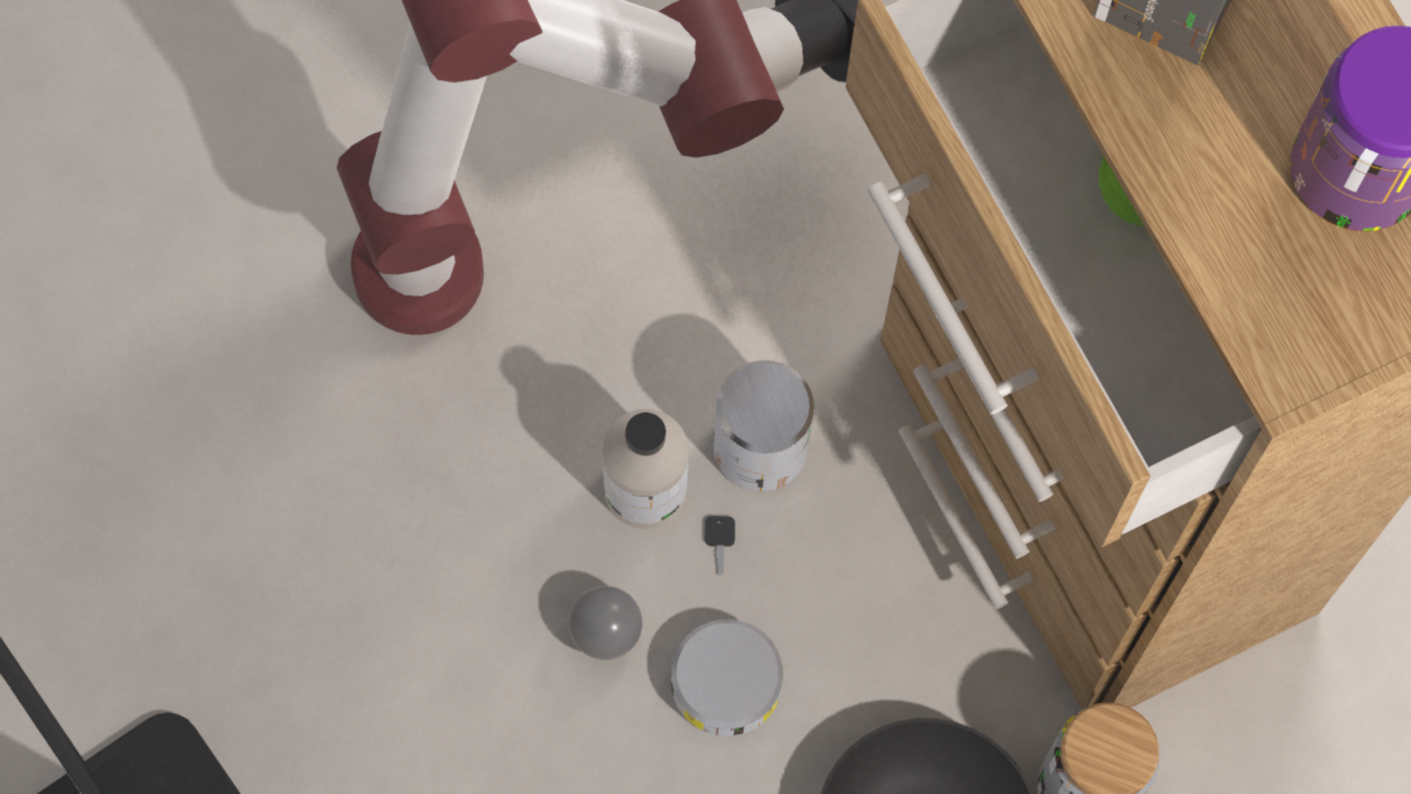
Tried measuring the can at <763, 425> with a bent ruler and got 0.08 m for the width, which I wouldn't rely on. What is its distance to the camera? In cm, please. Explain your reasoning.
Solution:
Actual size ≈ 7.2 cm
Edges: (715, 421), (811, 430)
Apparent size = √((811 − 715)² + (430 − 421)²) = 96 px
Focal length ≈ 3360 px
Depth = focal length × actual size ÷ apparent size = 3360 × 7.2 ÷ 96 = 252.0 cm
